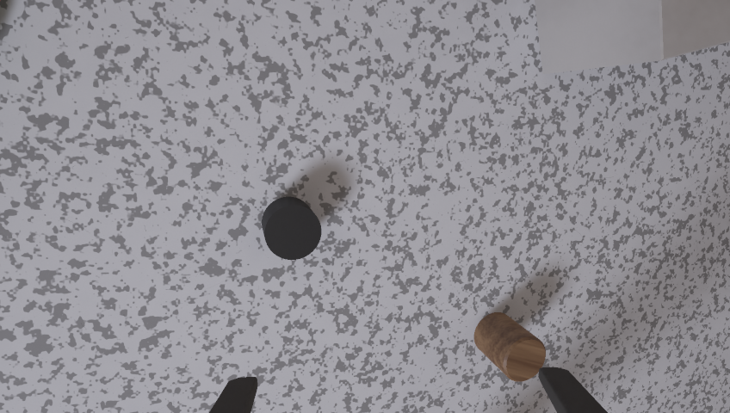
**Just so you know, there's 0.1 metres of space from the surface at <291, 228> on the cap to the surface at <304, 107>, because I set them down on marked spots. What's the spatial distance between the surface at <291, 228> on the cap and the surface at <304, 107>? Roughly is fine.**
0.1 metres

